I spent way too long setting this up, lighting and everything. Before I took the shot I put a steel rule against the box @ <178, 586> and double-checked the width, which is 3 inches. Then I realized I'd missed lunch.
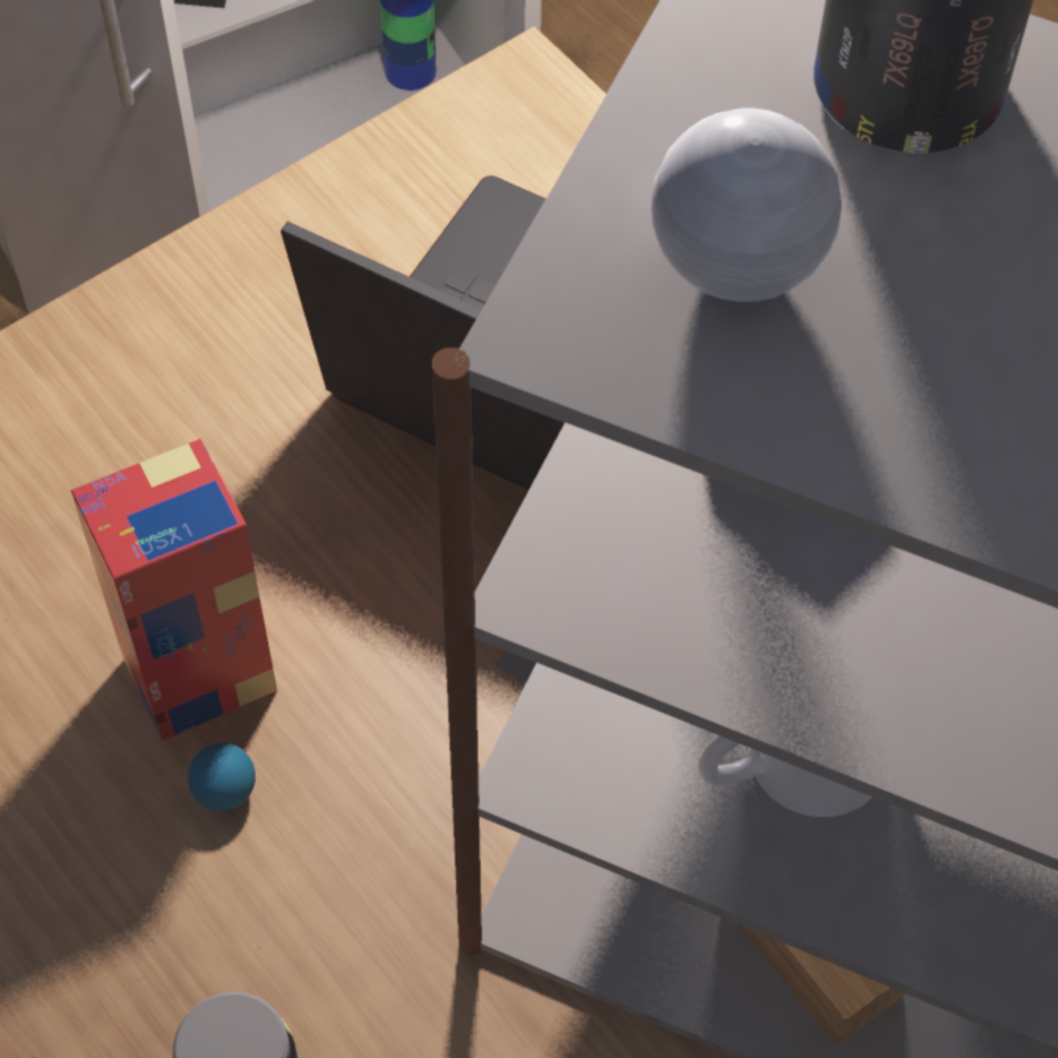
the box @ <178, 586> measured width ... 3 inches.
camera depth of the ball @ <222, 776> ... 45 inches.
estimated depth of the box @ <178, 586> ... 42 inches.
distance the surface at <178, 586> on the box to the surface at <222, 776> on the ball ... 5 inches.
